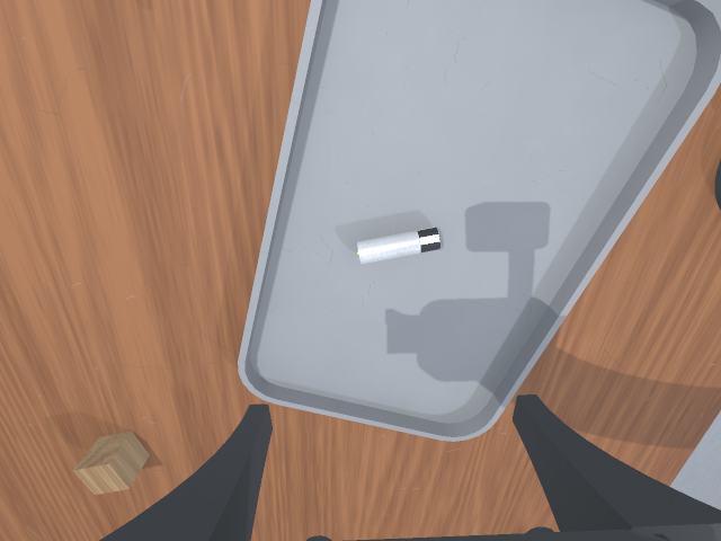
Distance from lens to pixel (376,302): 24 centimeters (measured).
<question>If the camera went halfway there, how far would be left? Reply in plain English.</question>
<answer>That comes to 12 centimeters.</answer>
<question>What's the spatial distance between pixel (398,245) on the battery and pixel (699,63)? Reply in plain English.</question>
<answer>17.9 centimeters</answer>
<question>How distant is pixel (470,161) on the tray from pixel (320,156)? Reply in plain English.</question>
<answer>8.7 centimeters</answer>
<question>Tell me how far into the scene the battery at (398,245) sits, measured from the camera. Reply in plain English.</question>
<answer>It's 20.7 centimeters away.</answer>
